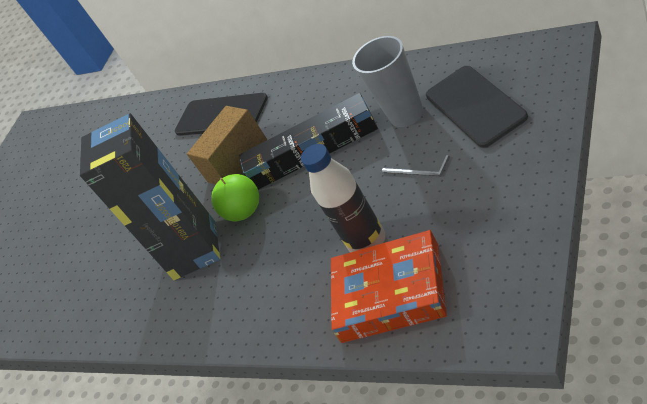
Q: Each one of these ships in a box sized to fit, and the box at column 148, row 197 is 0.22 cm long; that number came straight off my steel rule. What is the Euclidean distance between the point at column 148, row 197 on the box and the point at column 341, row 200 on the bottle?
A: 0.238 metres
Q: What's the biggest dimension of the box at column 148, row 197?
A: About 0.219 metres, going by the photo. Is 0.22 cm a typo?
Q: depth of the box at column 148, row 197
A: 1.037 metres
